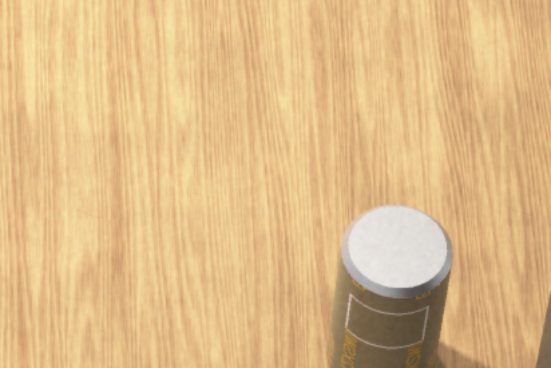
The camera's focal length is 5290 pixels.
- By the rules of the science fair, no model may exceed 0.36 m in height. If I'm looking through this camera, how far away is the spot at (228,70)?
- 3.31 m
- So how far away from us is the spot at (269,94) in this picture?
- 3.3 m
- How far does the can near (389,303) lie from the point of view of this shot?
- 3.08 m
